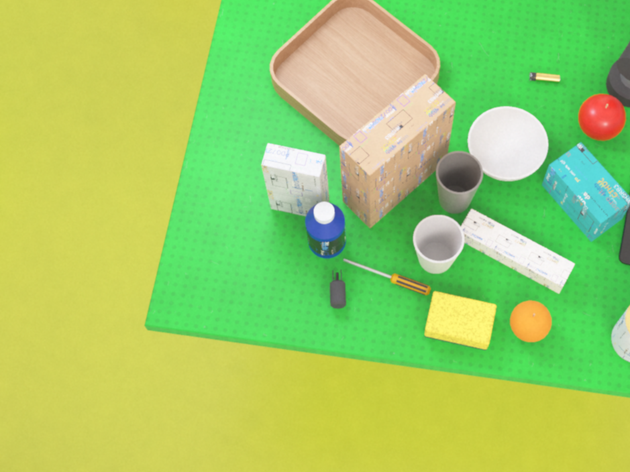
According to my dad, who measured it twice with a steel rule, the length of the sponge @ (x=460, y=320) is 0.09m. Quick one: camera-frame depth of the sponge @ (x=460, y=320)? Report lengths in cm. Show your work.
Actual size = 9.0 cm (given)
Edges: (429, 314), (492, 327)
Apparent size = √((492 − 429)² + (327 − 314)²) = 64 px
Focal length ≈ 1110 px
Depth = focal length × actual size / apparent size = 1110 × 9.0 / 64 = 156.1 cm
